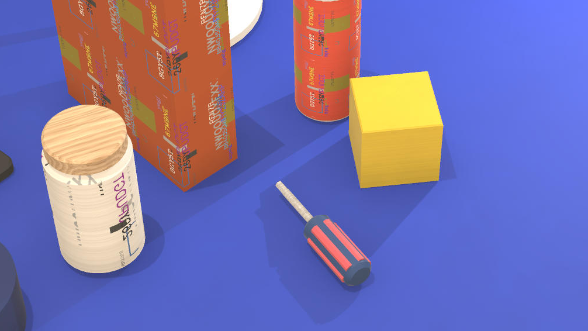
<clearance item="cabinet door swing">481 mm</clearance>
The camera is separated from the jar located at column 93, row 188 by 935 mm.
